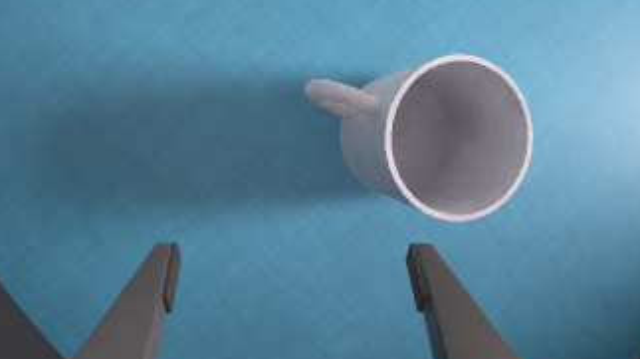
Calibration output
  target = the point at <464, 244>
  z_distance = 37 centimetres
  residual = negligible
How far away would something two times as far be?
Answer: It works out to 74 centimetres.
